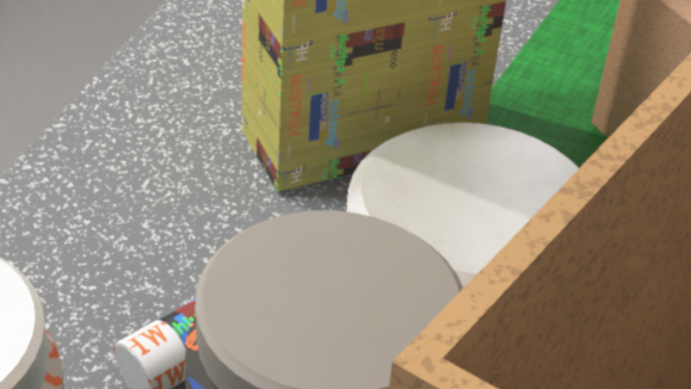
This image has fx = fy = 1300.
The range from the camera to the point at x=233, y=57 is 55.5 cm.
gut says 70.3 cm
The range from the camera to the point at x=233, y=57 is 55.5 cm.
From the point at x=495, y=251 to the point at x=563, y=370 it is 14.9 cm.
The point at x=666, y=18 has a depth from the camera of 47.2 cm.
